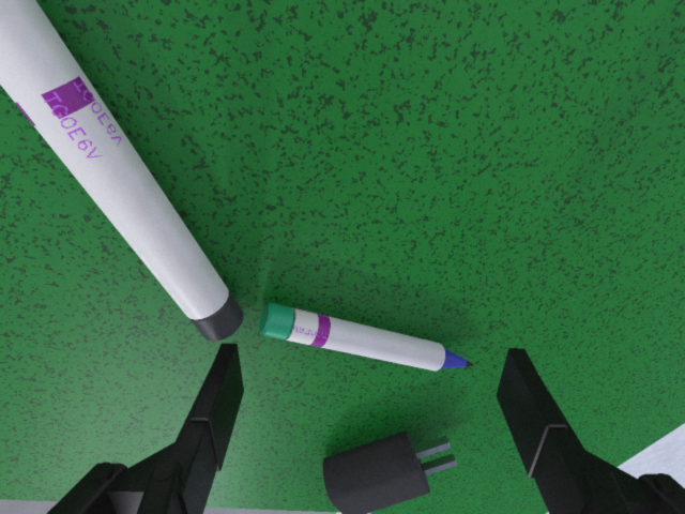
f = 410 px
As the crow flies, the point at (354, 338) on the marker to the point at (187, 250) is 6.9 centimetres.
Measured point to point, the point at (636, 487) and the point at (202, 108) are 14.5 centimetres apart.
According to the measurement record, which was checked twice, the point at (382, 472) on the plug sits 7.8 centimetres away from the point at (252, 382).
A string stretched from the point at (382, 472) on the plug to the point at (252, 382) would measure 7.8 centimetres.
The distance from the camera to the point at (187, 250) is 10.9 centimetres.
